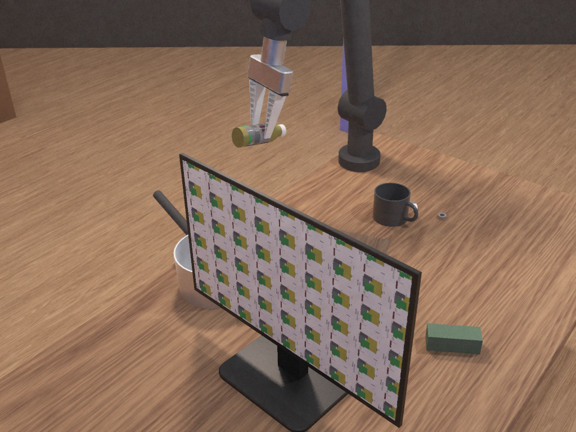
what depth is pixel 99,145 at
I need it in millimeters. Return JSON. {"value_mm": 3422}
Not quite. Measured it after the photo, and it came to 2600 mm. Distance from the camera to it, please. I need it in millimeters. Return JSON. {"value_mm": 2600}
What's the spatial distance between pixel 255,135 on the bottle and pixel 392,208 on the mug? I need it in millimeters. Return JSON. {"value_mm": 291}
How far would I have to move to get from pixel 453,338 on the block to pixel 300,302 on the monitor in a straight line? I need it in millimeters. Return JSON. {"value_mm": 272}
